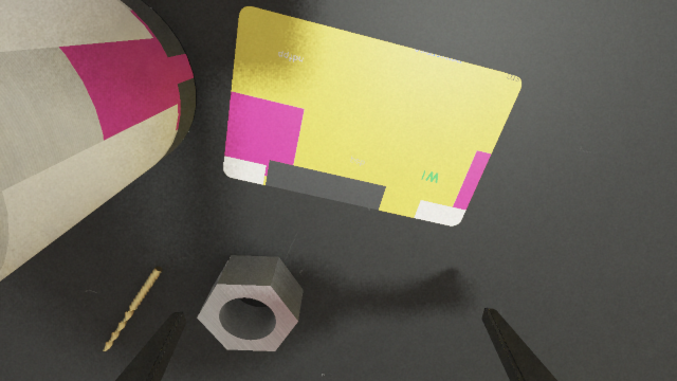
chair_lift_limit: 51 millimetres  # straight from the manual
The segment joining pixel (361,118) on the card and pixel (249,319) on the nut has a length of 91 millimetres.
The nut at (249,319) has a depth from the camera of 142 millimetres.
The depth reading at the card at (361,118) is 112 millimetres.
